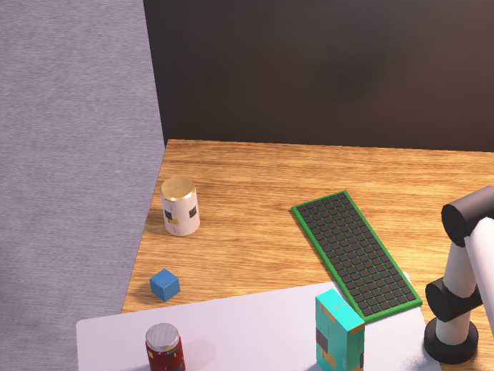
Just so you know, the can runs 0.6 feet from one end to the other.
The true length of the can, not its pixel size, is 0.6 feet.
